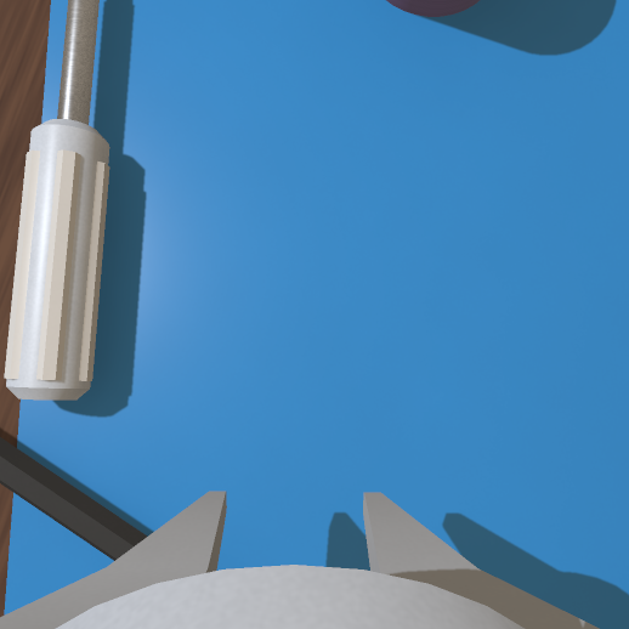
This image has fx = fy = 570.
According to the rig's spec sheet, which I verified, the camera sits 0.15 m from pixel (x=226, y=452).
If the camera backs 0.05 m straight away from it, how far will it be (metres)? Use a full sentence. That would be 0.2 m.
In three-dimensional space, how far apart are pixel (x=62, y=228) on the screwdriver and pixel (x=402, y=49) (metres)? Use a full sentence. The distance from pixel (x=62, y=228) on the screwdriver to pixel (x=402, y=49) is 0.107 m.
